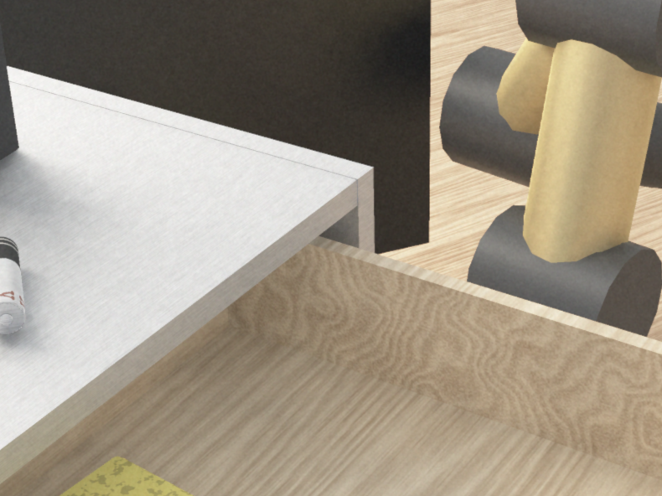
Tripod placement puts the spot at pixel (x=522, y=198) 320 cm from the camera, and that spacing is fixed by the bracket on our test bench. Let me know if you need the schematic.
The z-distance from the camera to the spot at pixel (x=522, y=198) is 320 cm.
